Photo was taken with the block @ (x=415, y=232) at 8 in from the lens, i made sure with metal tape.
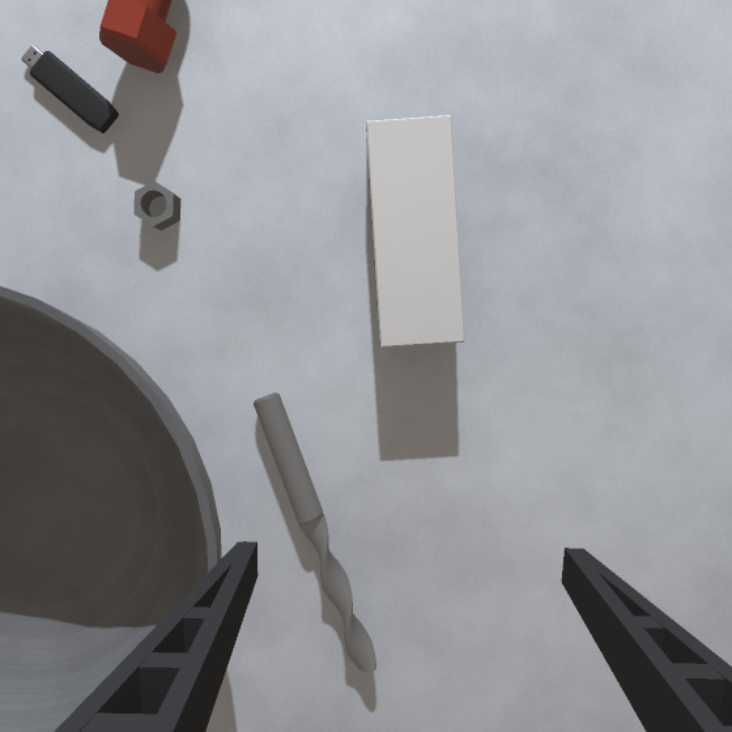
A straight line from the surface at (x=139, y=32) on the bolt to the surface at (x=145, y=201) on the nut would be 2.4 in long.
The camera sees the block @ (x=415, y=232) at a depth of 8 in.
